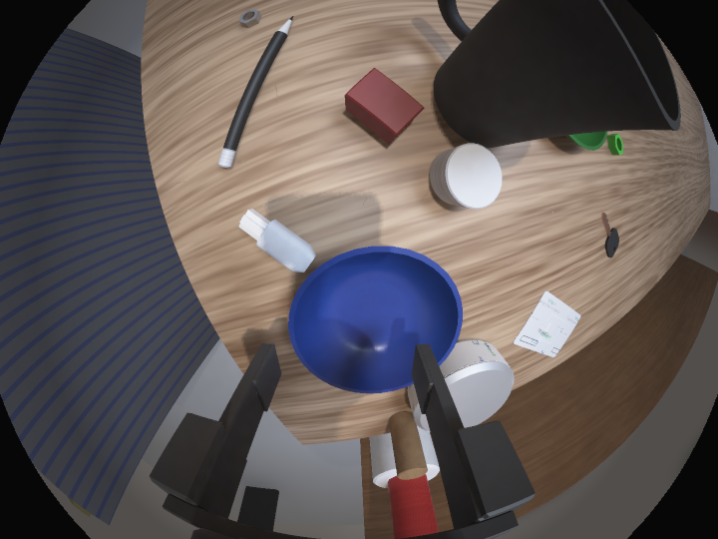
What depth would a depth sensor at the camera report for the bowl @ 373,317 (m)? roughly 0.149 metres
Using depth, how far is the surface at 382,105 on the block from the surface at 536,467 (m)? roughly 0.581 metres
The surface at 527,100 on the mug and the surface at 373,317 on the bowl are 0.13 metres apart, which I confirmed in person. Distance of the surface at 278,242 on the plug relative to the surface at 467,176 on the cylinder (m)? roughly 0.095 metres
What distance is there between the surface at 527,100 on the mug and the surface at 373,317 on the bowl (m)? 0.13 metres
